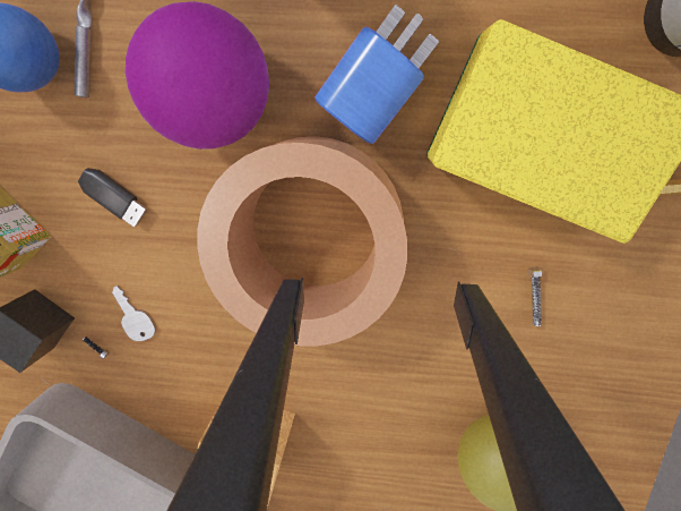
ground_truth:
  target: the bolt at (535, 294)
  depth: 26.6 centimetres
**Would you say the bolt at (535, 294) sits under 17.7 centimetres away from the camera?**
Nope.

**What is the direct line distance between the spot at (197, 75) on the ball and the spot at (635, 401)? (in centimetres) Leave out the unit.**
31.9

